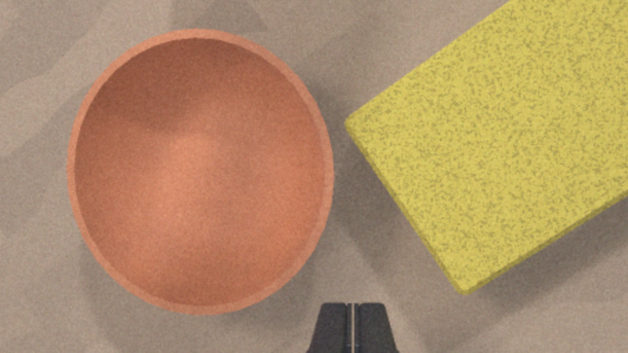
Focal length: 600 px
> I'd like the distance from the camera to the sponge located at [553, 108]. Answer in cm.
18.1 centimetres
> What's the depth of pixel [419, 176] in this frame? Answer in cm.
19.2 centimetres
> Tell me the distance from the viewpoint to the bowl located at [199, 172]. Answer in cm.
23.4 centimetres
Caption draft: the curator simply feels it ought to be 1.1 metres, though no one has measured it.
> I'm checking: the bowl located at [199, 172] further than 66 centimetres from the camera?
no
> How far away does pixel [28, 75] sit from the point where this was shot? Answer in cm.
25.4 centimetres
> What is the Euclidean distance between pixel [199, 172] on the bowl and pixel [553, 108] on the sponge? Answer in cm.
13.1 centimetres
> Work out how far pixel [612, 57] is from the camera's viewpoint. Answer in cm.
17.6 centimetres
